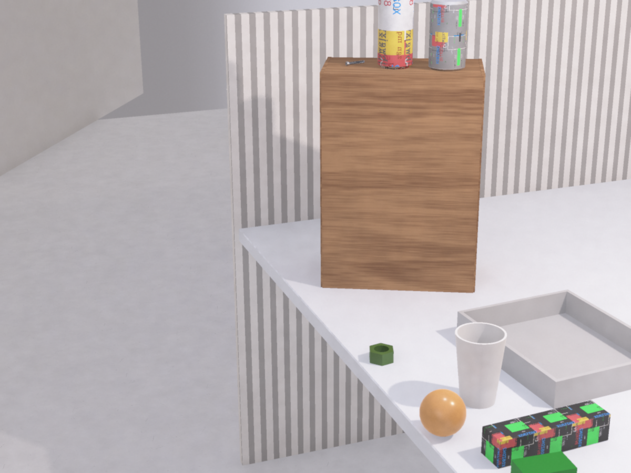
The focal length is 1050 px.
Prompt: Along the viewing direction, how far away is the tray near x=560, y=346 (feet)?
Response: 5.8 feet

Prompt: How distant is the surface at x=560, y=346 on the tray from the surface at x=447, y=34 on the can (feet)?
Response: 1.9 feet

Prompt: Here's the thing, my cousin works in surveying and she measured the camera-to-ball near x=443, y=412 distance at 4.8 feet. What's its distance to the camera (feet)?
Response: 4.8 feet

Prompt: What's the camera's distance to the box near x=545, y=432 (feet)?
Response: 4.7 feet

